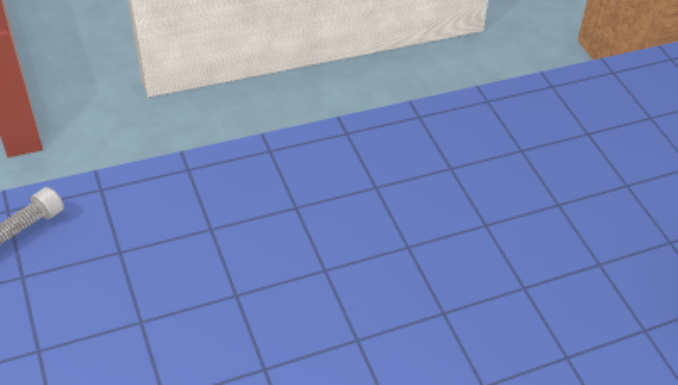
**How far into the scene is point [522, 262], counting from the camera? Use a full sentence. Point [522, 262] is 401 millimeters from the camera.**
In camera coordinates, point [522, 262] has a depth of 401 millimeters.

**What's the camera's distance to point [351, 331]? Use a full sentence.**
Along the camera's viewing axis, point [351, 331] is 377 millimeters out.

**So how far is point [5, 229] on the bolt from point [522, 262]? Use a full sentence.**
A string stretched from point [5, 229] on the bolt to point [522, 262] would measure 204 millimeters.

